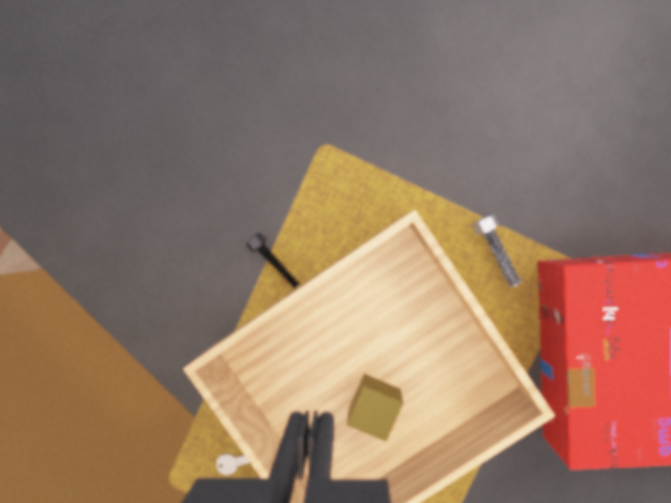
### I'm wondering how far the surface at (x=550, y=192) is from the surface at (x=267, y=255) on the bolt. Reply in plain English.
It comes to 265 millimetres.

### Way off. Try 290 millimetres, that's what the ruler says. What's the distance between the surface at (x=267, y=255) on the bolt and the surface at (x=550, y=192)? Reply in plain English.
290 millimetres

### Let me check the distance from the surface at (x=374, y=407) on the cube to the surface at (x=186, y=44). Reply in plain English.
I get 402 millimetres.

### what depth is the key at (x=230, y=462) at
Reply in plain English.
508 millimetres.

